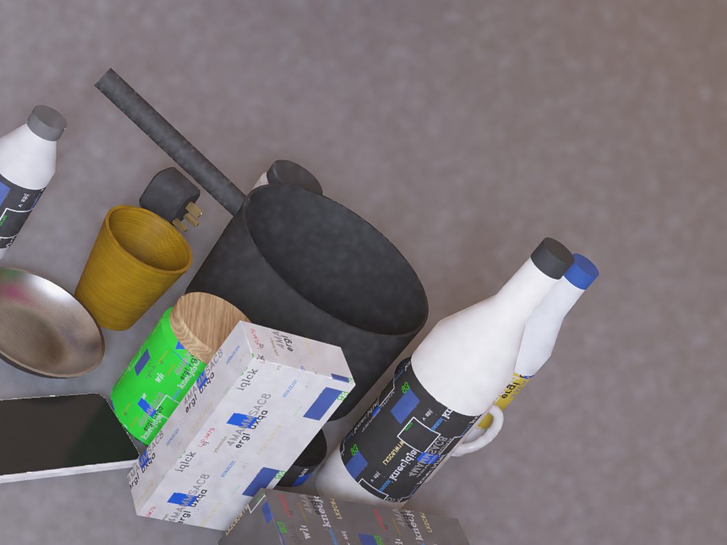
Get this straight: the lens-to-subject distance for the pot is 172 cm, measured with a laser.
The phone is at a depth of 132.6 cm.
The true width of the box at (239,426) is 11.4 cm.
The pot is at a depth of 172 cm.
